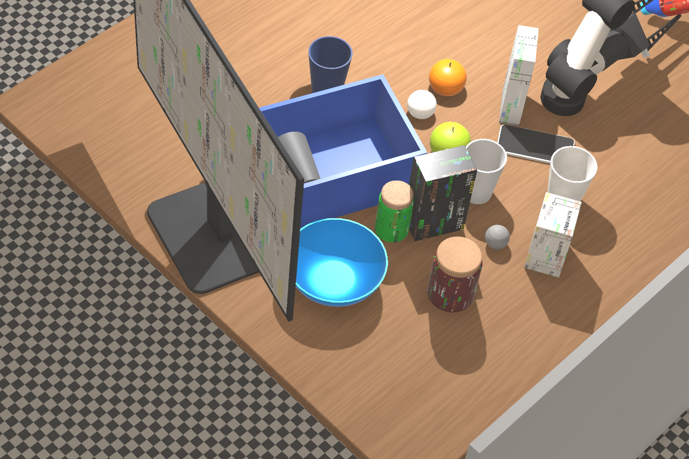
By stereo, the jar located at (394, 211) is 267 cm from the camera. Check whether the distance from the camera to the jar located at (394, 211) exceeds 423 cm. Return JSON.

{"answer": false}

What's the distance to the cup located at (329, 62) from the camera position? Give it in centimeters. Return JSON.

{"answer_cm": 293}

